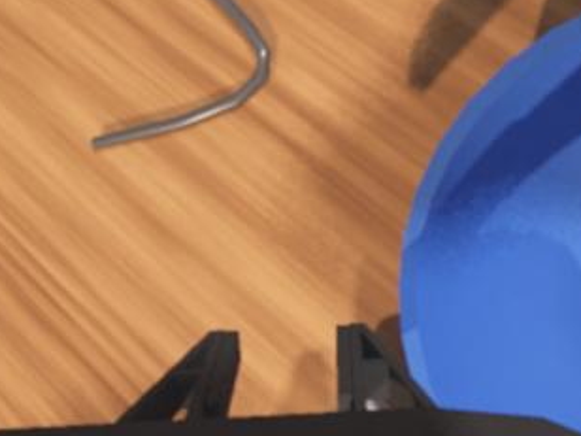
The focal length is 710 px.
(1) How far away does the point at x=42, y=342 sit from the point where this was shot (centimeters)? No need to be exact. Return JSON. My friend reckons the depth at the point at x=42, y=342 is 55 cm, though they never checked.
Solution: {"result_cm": 20}
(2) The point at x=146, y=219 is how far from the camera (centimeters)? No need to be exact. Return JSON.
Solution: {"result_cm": 18}
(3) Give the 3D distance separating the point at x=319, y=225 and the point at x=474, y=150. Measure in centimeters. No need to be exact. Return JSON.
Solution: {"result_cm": 5}
